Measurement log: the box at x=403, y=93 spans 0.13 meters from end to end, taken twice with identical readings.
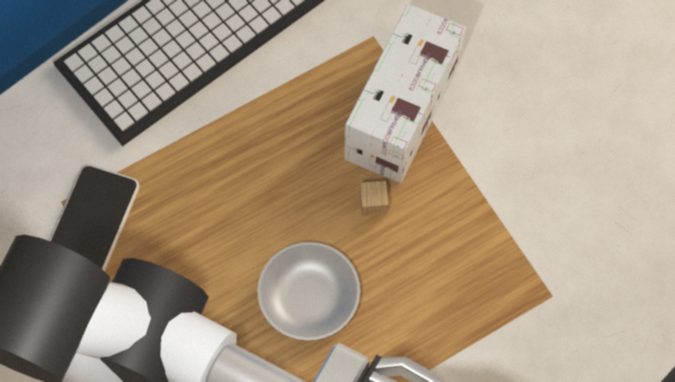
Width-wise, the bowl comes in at 0.08 meters.
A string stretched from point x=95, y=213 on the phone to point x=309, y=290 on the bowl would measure 0.18 meters.
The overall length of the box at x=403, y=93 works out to 0.13 meters.
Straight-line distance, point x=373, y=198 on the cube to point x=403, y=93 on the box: 0.08 meters.
